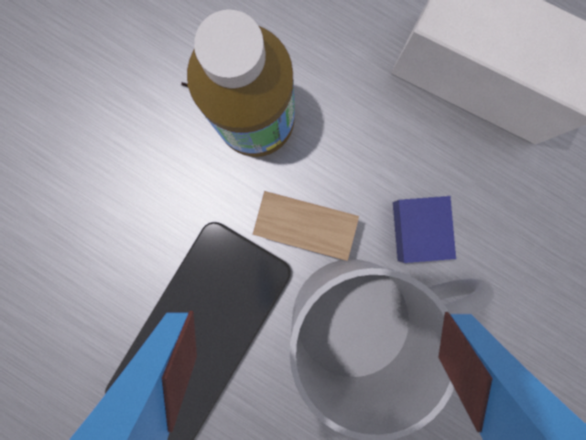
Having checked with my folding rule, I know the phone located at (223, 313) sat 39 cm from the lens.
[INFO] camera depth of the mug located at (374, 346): 39 cm
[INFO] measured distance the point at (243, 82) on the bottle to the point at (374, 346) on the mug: 26 cm
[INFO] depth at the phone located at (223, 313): 39 cm
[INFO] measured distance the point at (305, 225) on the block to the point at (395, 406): 16 cm
